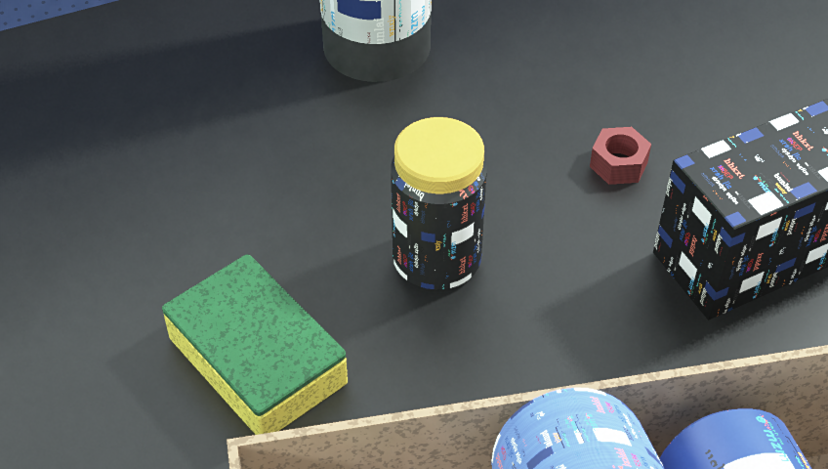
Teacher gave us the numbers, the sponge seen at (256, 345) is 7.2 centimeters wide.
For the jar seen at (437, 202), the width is 5.8 centimeters.
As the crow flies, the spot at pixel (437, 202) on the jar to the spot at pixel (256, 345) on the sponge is 14.1 centimeters.
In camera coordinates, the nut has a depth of 90.8 centimeters.
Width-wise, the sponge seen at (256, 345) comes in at 7.2 centimeters.
